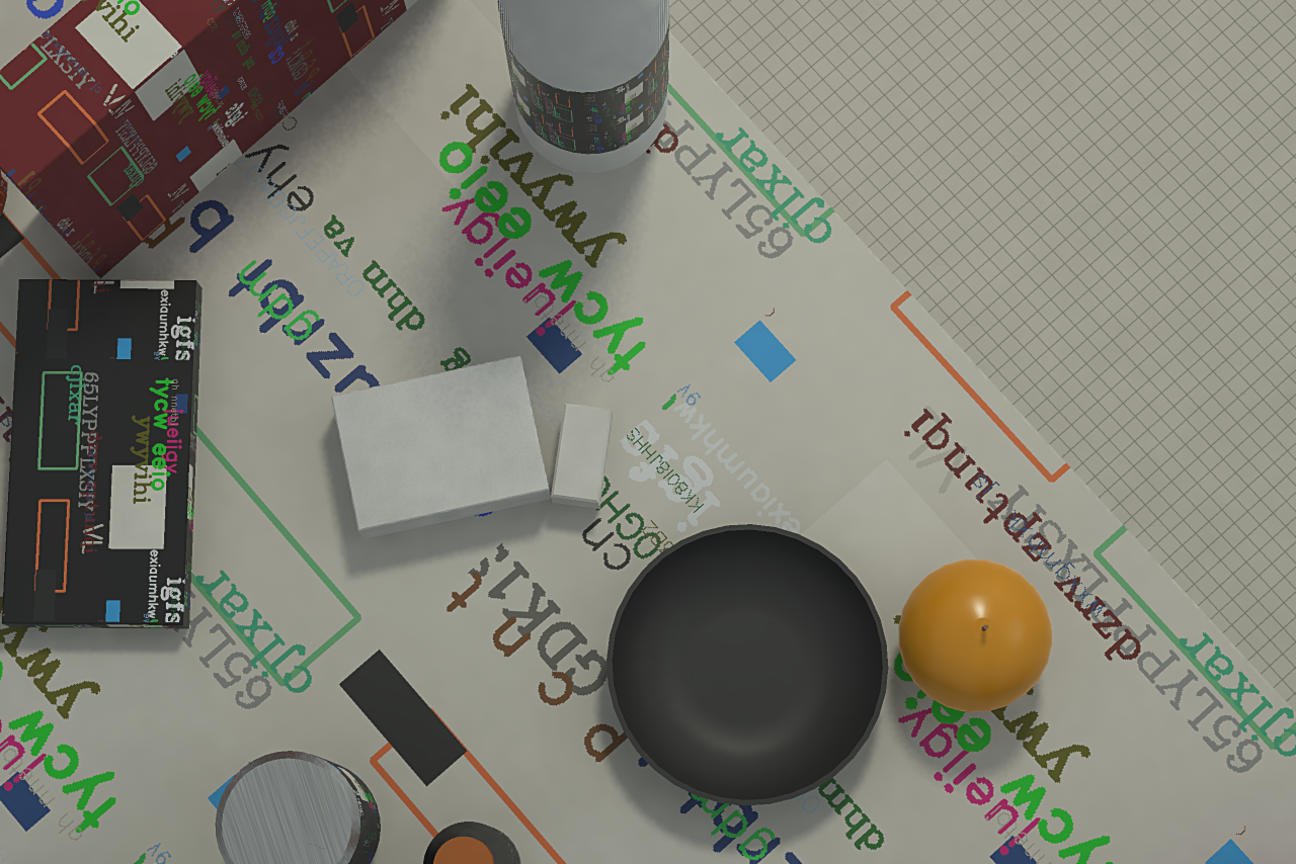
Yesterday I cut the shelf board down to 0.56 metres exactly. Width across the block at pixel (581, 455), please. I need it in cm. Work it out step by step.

Depth: about 144.8 cm
Edge pixels: (557, 452), (606, 459)
Span in pixels = sqrt((606 - 557)^2 + (459 - 452)^2) = 49 px
Focal length: about 2620 px
Actual span = depth * span in pixels / focal length = 144.8 * 49 / 2620 = 2.7 cm
